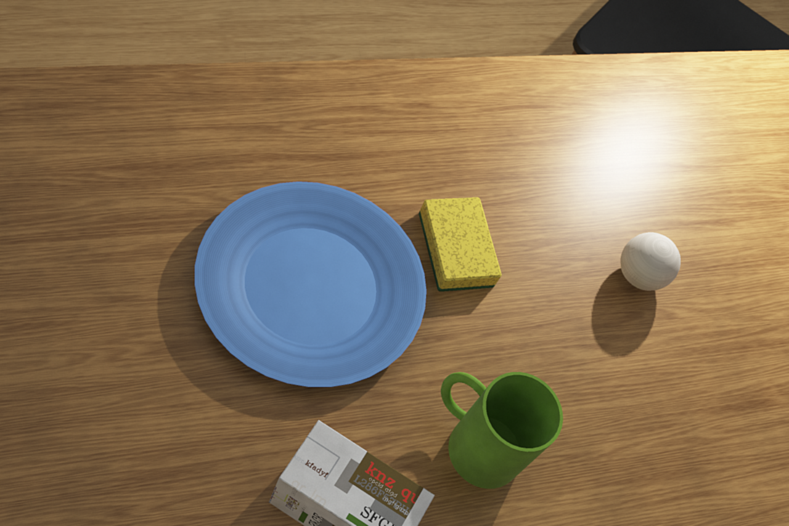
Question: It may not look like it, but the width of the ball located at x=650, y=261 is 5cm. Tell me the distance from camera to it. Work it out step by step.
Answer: Actual span = 5.0 cm (given)
Edges: (621, 261), (680, 261)
Span in pixels = 680 − 621 = 59 px
Focal length ≈ 960 px
Depth = focal length × actual span ÷ span in pixels = 960 × 5.0 ÷ 59 = 81.4 cm
